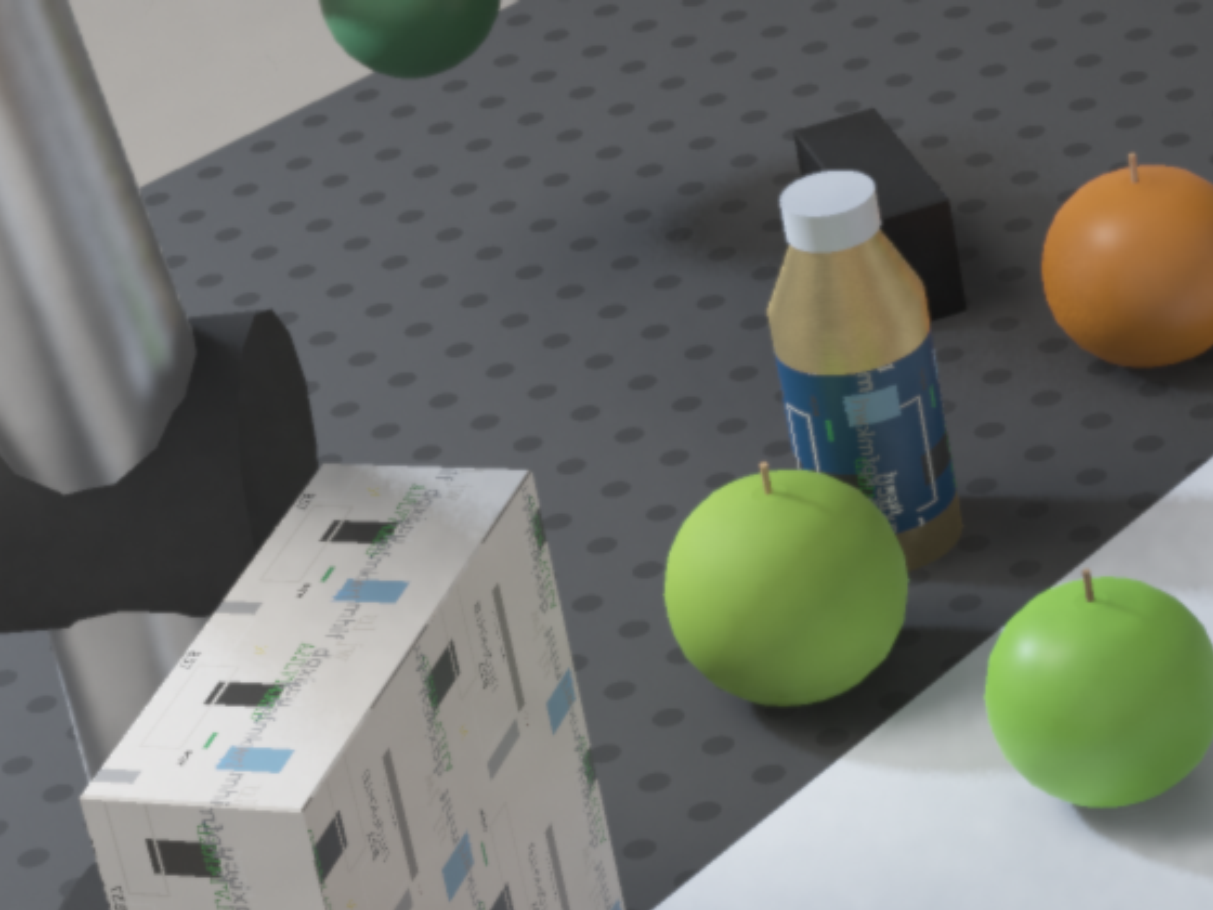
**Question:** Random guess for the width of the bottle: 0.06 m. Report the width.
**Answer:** about 0.05 m

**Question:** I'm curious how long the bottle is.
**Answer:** about 0.11 m

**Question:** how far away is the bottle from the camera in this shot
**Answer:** about 1.65 m

